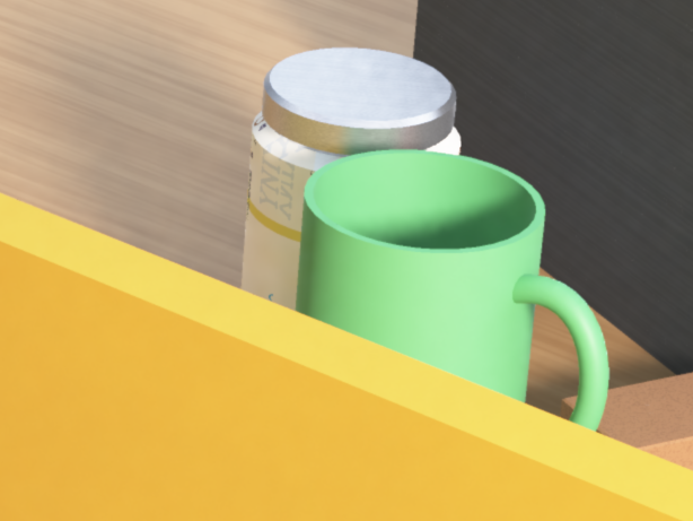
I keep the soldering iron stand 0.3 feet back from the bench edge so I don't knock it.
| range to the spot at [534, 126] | 4.7 feet |
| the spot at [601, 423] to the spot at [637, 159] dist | 0.4 feet |
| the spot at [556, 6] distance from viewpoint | 4.6 feet |
